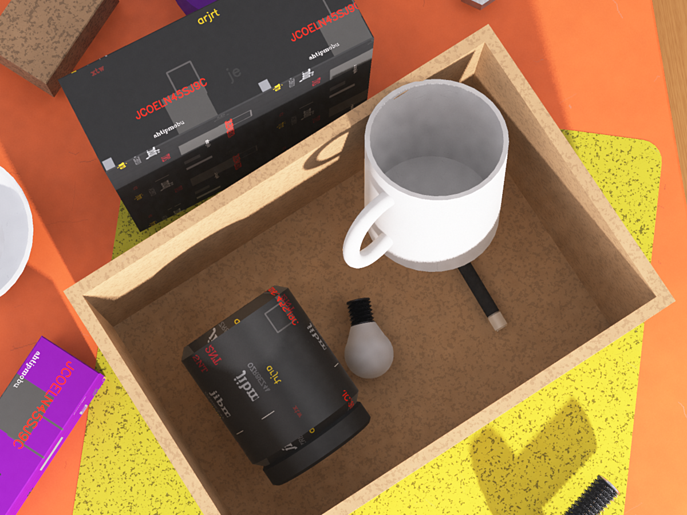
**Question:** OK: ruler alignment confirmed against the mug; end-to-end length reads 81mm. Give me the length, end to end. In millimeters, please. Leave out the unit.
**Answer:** 81

